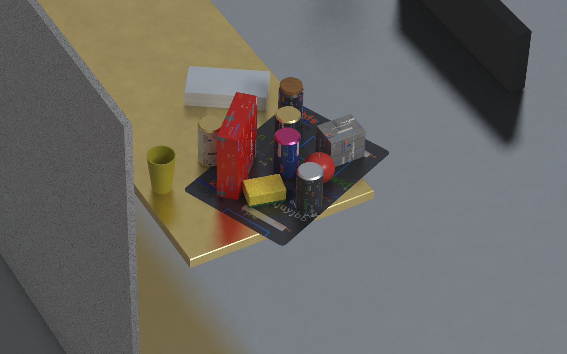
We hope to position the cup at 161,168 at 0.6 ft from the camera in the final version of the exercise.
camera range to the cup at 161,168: 17.8 ft
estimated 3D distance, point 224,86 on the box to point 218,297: 2.3 ft
